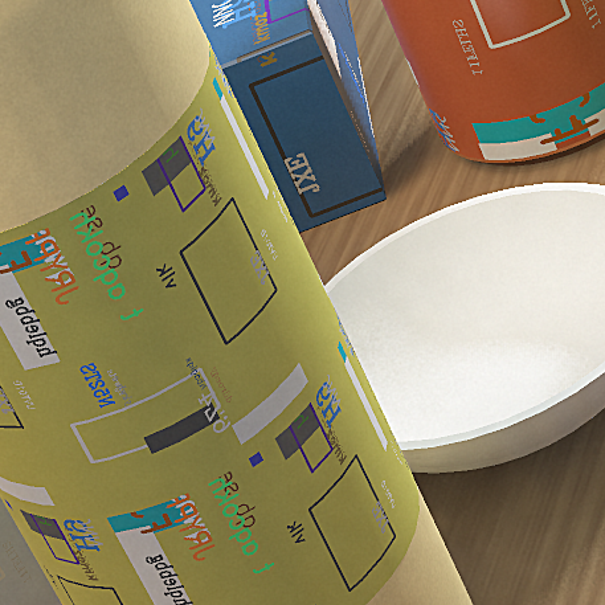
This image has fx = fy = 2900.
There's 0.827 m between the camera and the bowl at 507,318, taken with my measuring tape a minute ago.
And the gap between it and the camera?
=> 0.827 m
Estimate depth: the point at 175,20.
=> 0.617 m
